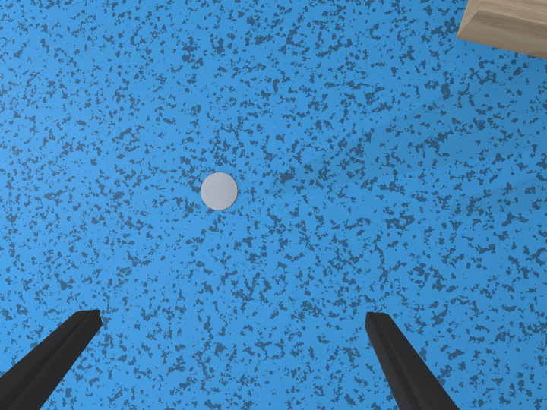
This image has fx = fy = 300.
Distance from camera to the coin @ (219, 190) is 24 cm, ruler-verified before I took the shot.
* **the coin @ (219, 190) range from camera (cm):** 24
